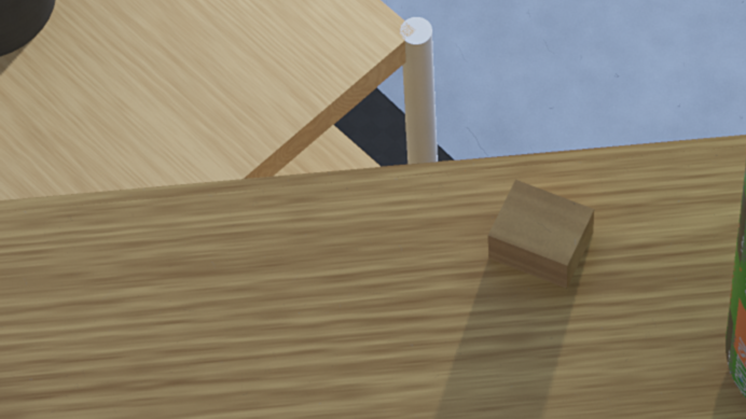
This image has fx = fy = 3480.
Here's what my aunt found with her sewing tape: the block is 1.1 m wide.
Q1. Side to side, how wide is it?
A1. 1.1 m can't be right. It looks like about 1.1 in.

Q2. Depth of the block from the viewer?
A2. Approximately 39.8 in

